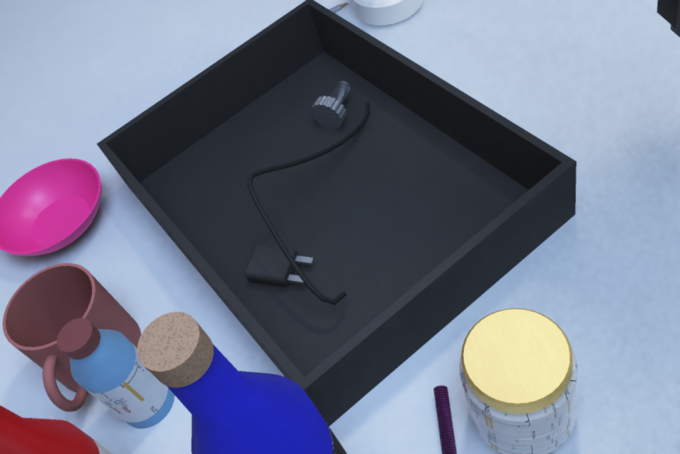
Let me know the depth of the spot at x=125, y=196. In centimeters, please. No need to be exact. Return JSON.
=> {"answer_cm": 83}
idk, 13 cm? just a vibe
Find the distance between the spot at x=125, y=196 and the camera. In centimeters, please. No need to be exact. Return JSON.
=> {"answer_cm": 83}
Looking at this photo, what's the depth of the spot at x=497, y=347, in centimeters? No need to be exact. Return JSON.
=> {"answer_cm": 50}
